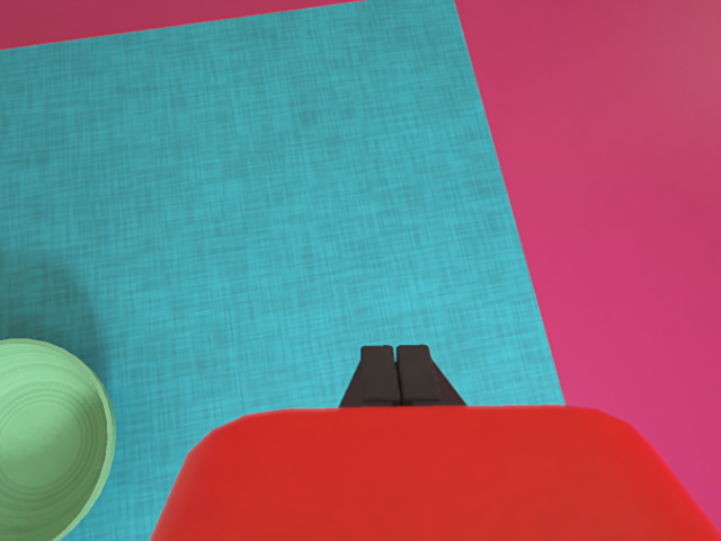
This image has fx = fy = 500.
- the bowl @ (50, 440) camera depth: 351mm
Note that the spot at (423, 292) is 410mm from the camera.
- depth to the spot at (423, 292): 410mm
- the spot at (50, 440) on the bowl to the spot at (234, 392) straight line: 137mm
